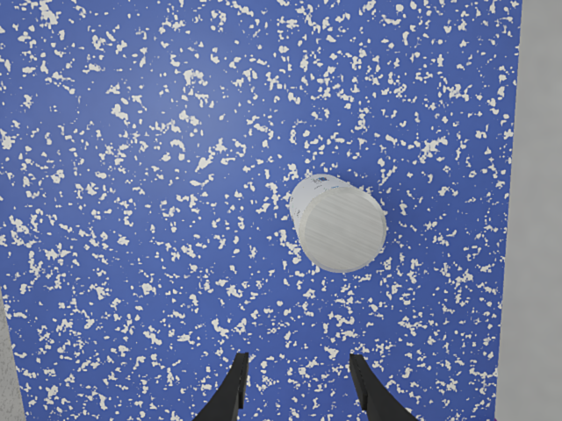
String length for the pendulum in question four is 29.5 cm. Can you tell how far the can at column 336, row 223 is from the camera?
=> 27.3 cm
